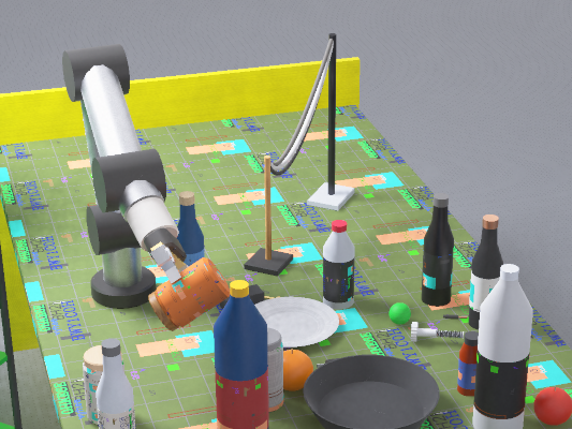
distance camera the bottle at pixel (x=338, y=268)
I'd say 276 centimetres.
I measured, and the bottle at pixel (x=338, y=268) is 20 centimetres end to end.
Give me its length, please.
It's 20 centimetres long.
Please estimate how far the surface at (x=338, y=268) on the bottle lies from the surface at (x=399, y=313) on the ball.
It comes to 17 centimetres.
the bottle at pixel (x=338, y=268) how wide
6 centimetres wide.
